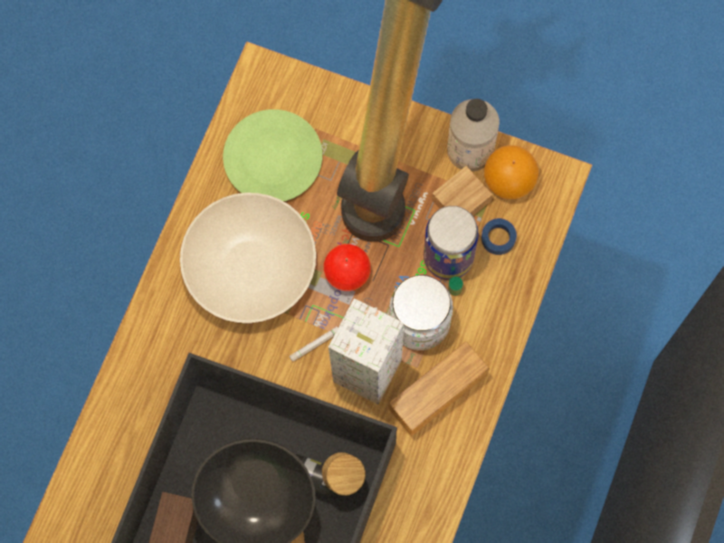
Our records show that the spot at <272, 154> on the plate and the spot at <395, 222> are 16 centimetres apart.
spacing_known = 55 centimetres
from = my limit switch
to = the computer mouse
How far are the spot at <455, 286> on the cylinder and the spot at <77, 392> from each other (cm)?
Straight line: 88 centimetres.

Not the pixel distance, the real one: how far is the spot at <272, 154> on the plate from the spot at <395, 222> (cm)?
Straight line: 16 centimetres.

